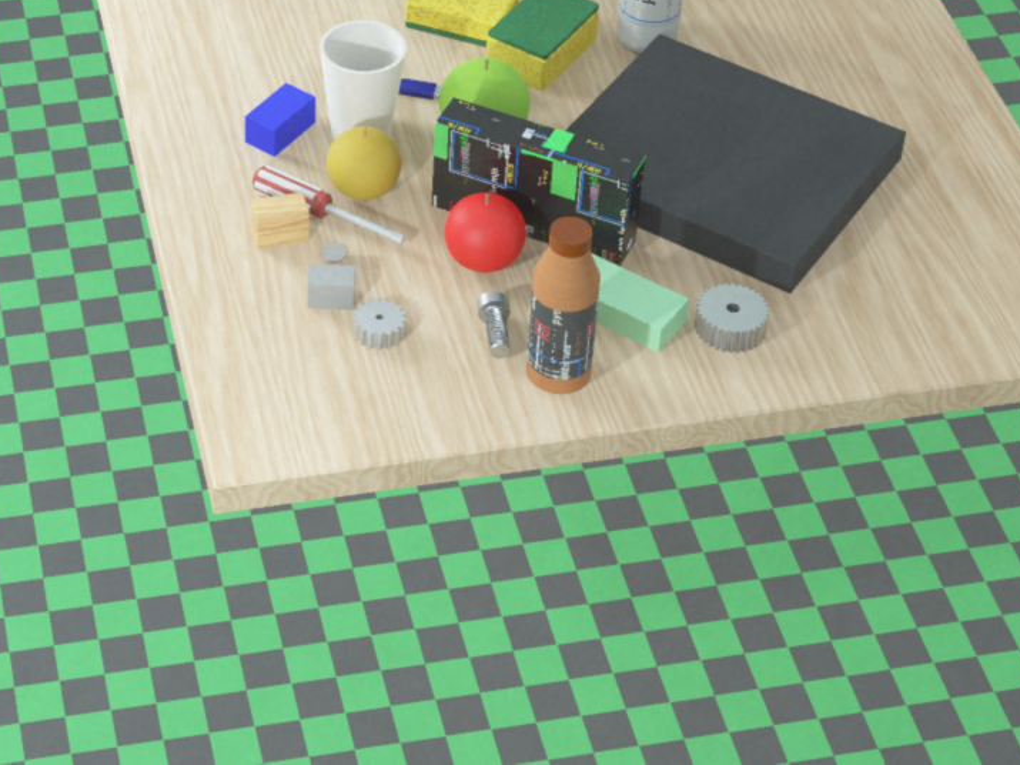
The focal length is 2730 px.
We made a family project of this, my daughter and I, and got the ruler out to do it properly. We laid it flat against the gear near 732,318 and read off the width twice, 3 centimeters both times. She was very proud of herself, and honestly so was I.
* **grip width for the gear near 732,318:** 3 centimeters
